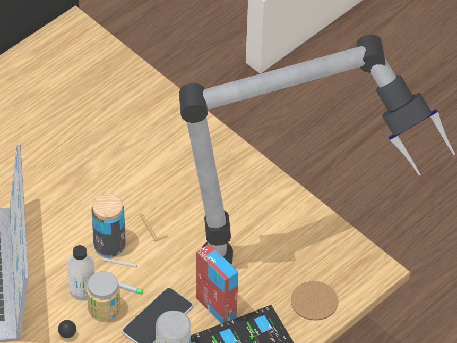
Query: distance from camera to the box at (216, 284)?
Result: About 13 feet from the camera.
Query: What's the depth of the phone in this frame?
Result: Estimated at 13.3 feet.
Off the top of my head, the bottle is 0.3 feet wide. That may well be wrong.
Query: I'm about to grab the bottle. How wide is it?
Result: That'd be about 0.2 feet.
